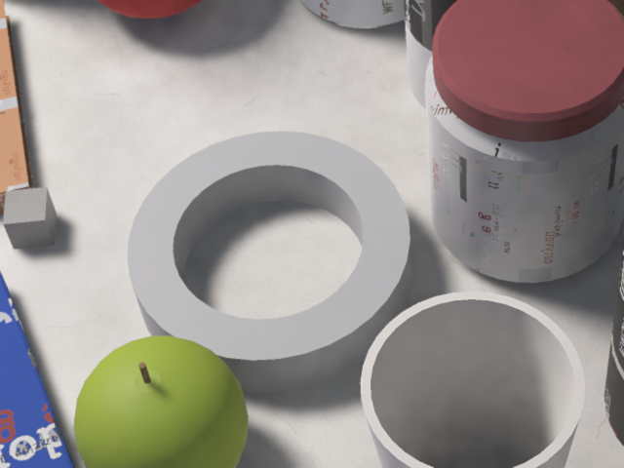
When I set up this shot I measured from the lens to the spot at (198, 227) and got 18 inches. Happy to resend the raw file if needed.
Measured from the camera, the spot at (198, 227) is 18 inches away.
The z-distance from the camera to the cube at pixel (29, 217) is 17.9 inches.
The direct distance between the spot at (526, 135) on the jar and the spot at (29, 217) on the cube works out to 6.2 inches.
